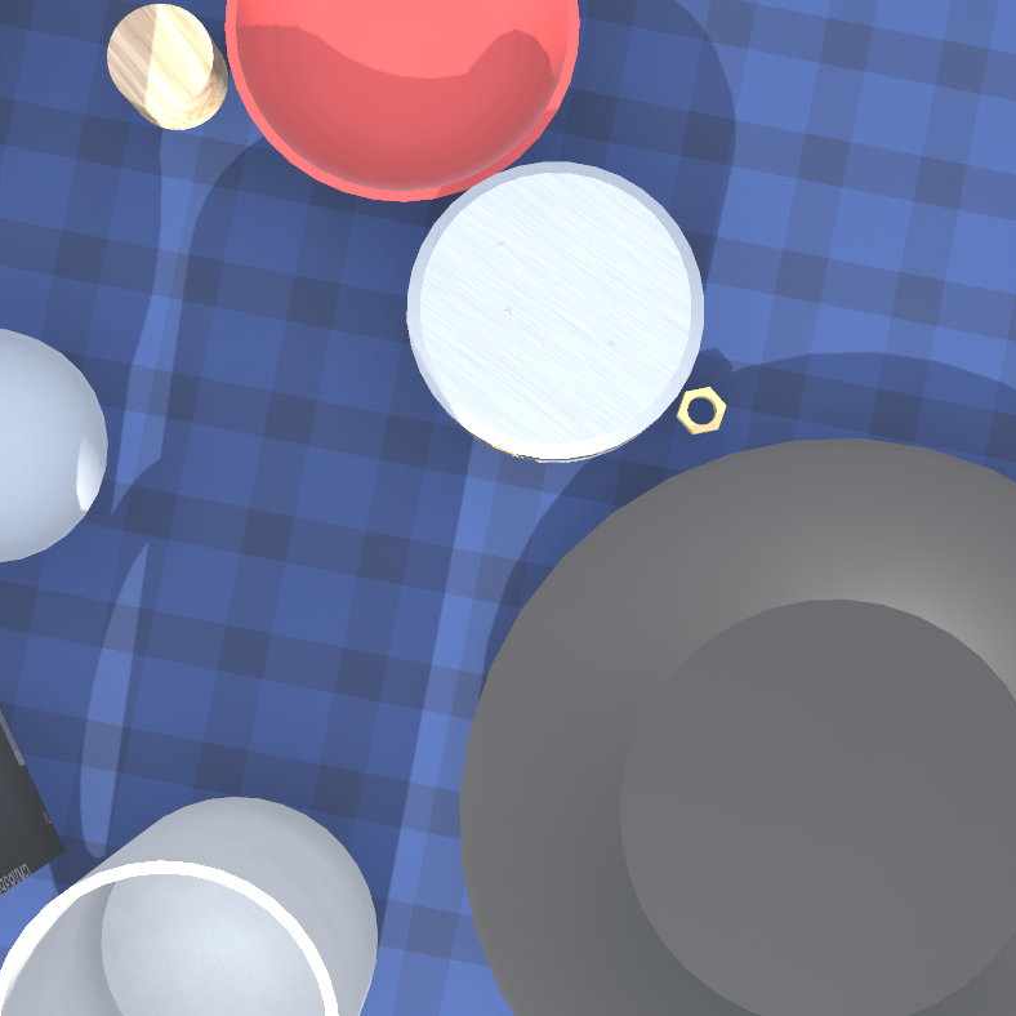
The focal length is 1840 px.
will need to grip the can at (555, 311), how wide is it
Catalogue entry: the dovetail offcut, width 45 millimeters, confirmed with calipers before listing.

84 millimeters

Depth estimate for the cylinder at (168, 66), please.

530 millimeters

